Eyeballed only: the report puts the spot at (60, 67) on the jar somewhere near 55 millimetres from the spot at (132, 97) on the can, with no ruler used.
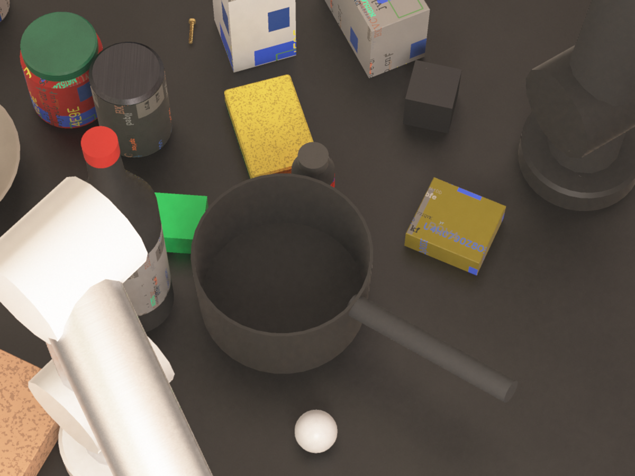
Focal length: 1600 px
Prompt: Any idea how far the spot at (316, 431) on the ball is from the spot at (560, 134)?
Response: 366 millimetres

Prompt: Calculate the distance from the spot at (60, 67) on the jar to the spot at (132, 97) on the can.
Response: 83 millimetres

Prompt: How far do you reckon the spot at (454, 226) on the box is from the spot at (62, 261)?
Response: 558 millimetres

